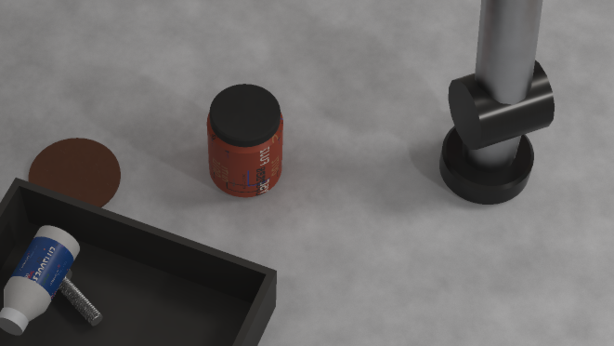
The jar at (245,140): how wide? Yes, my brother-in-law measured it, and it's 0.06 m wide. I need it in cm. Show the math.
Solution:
Real span ≈ 6.0 cm (from the question)
So the width is 6.0 cm.
